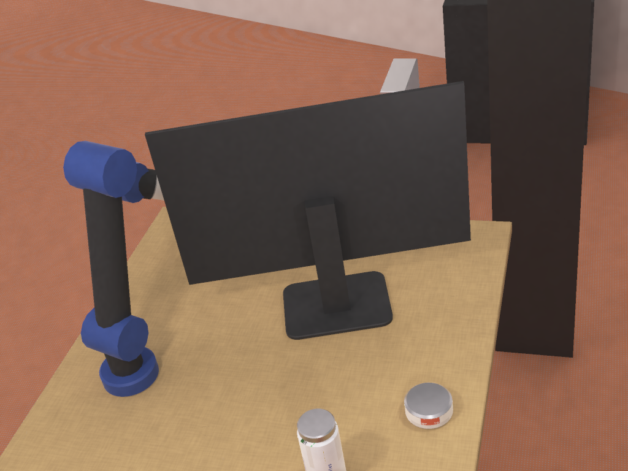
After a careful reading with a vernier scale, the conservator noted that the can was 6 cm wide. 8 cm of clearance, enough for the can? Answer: Yes
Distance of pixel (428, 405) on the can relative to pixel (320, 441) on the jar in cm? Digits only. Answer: 18
